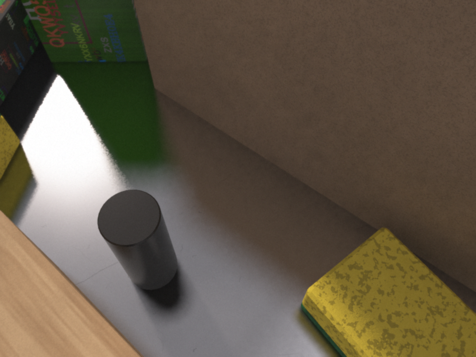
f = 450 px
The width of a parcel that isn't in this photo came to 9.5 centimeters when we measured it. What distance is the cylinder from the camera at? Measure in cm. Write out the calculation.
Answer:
True size ≈ 2.8 cm
Opposite edges: (115, 255), (164, 223)
Size in pixels = √((164 − 115)² + (255 − 223)²) = 59 px
Distance from the camera = focal length × true size / size in pixels = 450 × 2.8 / 59 = 21.4 cm
